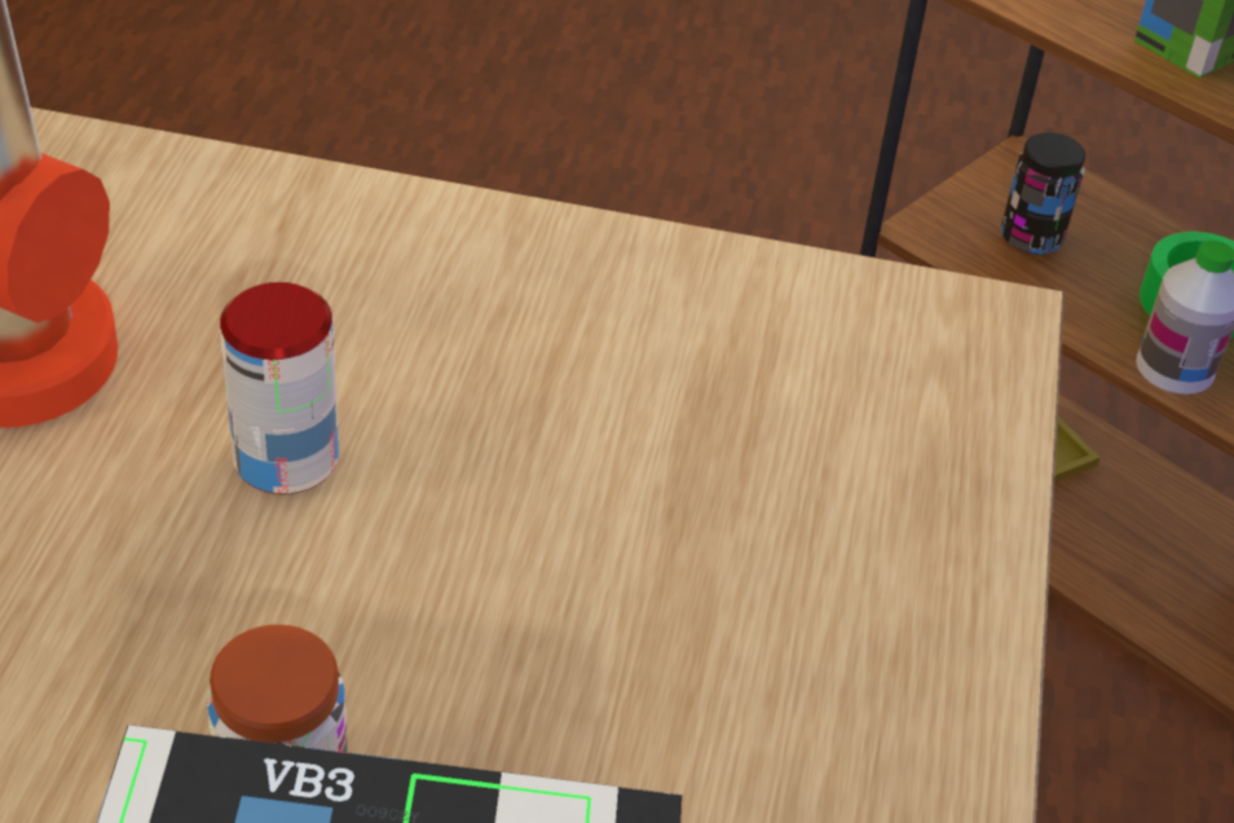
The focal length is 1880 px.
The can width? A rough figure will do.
Looks like 0.06 meters.
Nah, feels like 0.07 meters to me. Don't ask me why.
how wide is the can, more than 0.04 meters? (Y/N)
Y
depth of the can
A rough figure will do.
Estimated at 1.09 meters.
